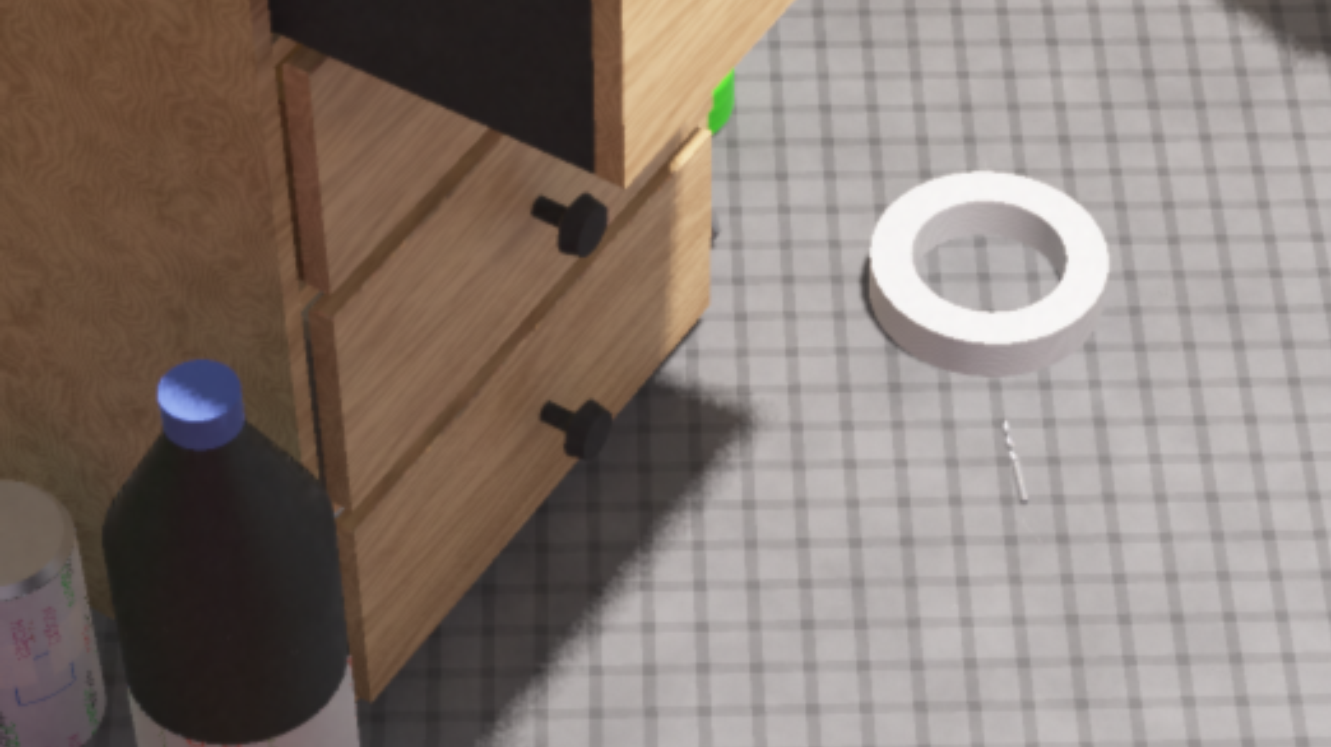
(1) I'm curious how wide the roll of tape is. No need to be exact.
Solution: 0.1 m
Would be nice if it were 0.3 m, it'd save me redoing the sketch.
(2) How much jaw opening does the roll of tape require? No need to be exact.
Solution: 0.1 m
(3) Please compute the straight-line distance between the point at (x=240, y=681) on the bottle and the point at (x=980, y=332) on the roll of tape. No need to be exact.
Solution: 0.5 m
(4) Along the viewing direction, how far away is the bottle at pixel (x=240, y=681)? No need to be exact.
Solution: 1.4 m
